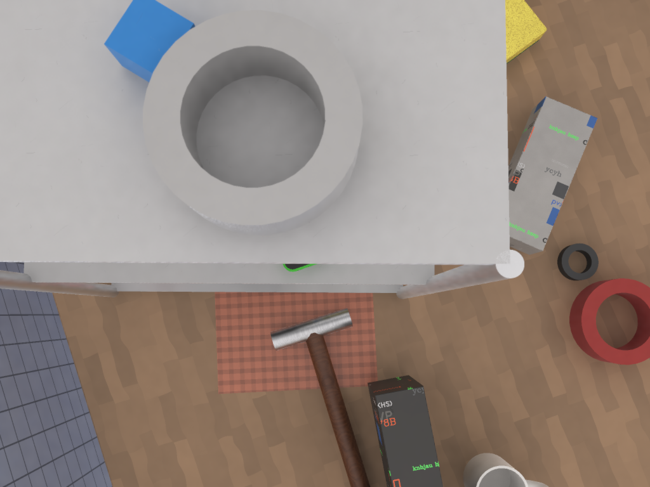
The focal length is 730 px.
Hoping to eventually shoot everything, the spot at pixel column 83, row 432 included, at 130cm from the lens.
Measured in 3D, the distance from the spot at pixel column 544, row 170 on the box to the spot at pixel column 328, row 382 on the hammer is 40.3cm.
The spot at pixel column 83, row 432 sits 142.8cm from the camera.
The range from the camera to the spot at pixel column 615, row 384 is 100.3cm.
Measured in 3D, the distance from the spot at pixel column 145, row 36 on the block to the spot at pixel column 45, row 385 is 108cm.
